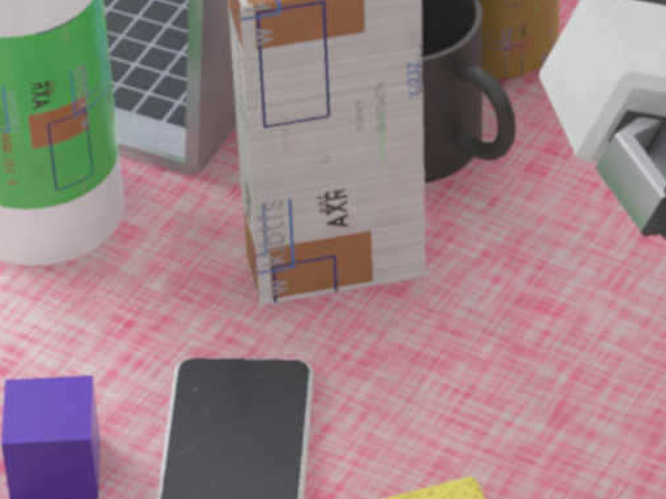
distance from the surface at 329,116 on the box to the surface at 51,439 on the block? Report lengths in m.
0.21 m
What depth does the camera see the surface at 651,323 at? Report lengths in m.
1.54 m
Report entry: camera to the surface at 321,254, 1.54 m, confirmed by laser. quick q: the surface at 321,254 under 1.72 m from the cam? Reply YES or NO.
YES
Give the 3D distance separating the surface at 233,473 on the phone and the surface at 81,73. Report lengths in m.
0.22 m
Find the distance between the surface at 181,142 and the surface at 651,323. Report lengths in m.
0.28 m
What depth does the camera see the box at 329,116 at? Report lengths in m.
1.48 m
